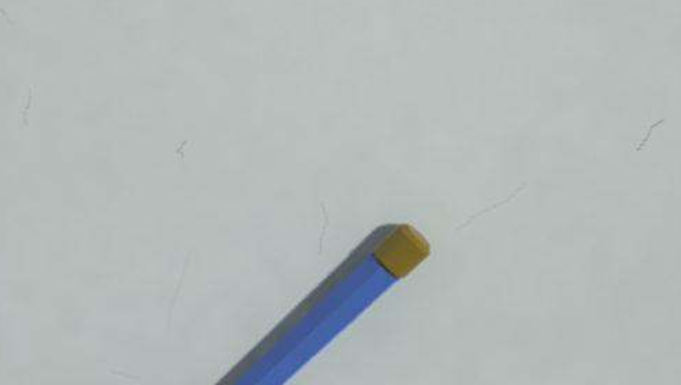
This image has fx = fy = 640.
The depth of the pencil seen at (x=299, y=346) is 13.2 cm.
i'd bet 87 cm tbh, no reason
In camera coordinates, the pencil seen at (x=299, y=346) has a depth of 13.2 cm.
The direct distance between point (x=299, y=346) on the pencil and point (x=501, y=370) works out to 4.6 cm.
